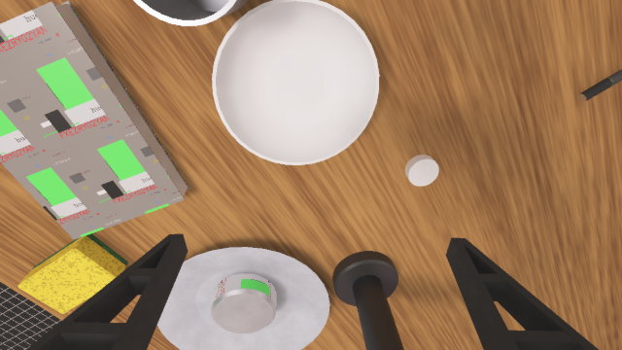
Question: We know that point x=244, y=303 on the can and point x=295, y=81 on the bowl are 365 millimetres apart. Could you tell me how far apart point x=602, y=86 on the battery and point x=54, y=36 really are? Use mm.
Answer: around 681 millimetres

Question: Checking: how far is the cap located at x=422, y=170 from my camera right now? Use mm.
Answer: around 491 millimetres

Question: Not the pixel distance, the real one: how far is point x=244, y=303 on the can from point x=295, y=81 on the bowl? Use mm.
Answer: 365 millimetres

